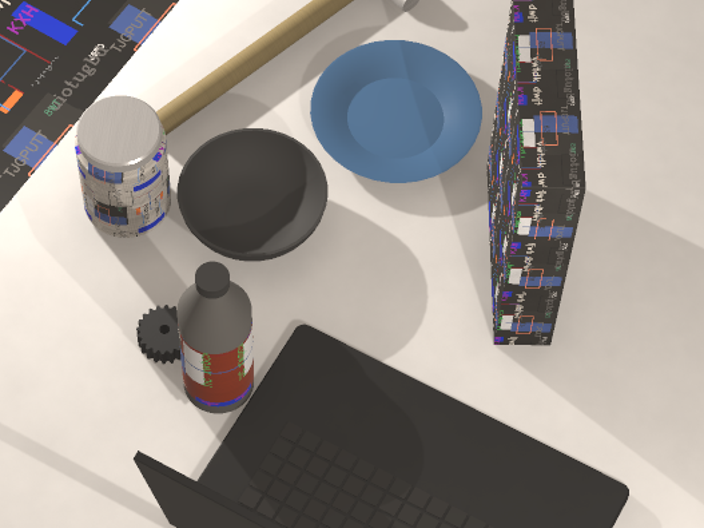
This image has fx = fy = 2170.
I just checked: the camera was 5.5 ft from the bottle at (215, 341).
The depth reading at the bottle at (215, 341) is 5.5 ft.
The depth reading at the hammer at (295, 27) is 6.4 ft.
